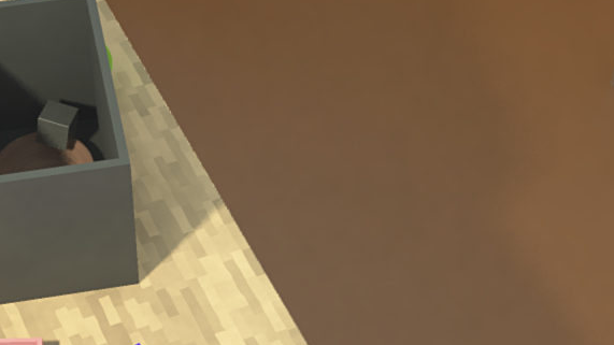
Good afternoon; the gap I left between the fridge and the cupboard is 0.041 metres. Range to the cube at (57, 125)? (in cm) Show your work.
Physical size ≈ 5.1 cm
Endpoints: (37, 119), (76, 131)
Size in pixels = sqrt((76 - 37)^2 + (131 - 119)^2) = 41 px
Focal length ≈ 1710 px
Depth = focal length * physical size / size in pixels = 1710 * 5.1 / 41 = 212.7 cm
